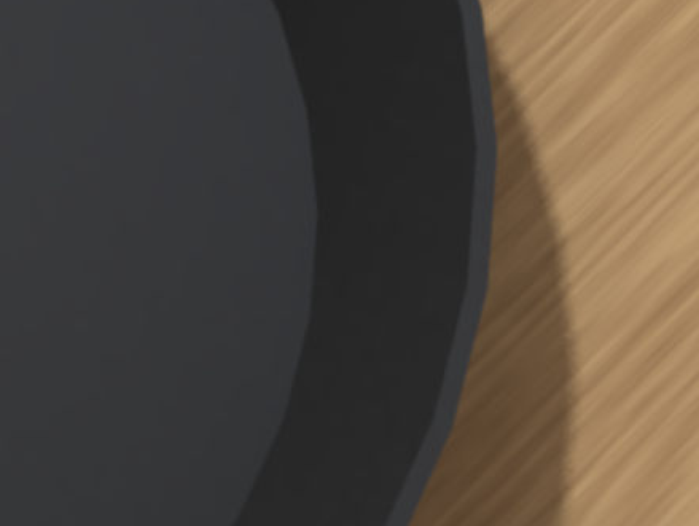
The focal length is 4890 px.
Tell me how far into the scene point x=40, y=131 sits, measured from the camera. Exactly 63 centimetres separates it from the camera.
63 centimetres.

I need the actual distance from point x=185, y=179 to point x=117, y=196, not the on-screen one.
About 0.9 centimetres.

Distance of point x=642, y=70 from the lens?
About 63.4 centimetres.

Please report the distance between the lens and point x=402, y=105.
About 60.9 centimetres.

